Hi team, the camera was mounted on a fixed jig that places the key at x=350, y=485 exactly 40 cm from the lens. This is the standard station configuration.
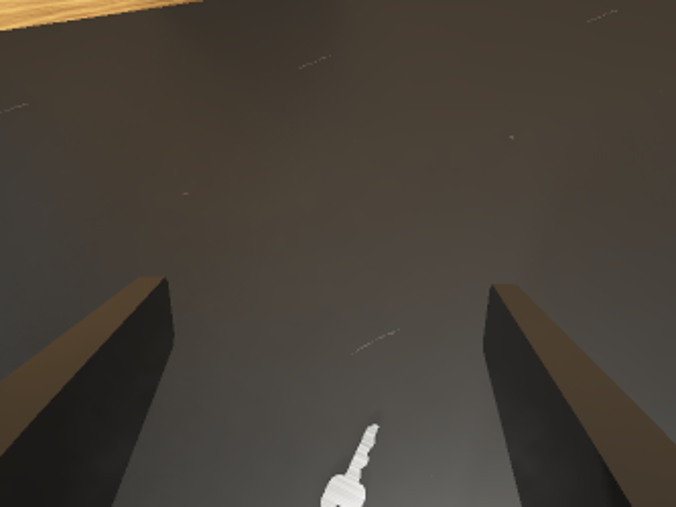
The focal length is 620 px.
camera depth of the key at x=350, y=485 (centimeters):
40
